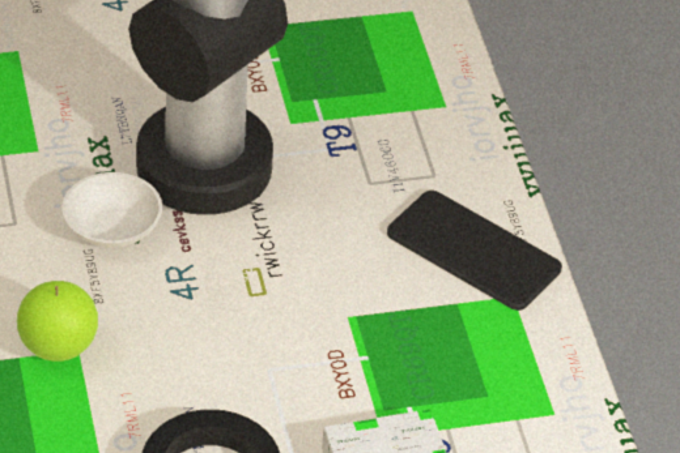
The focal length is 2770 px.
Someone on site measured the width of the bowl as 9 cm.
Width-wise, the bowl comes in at 9 cm.
